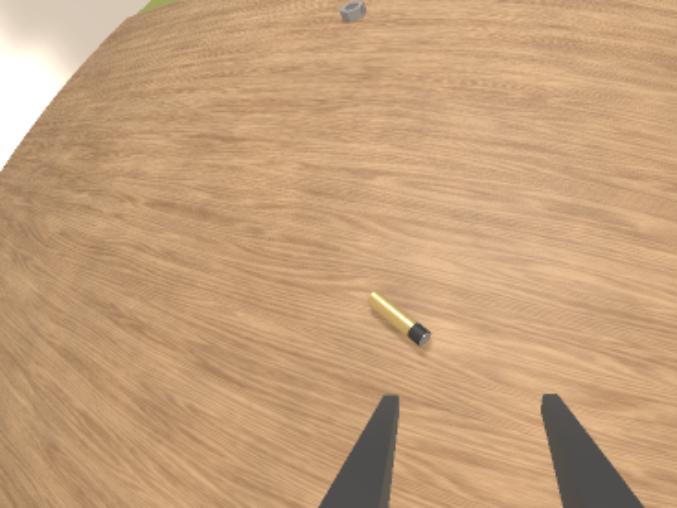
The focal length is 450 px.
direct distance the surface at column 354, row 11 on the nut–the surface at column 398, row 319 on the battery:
38.1 centimetres
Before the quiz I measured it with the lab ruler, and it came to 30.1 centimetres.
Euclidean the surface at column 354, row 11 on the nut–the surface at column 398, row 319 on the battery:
30.1 centimetres
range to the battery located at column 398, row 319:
20.3 centimetres
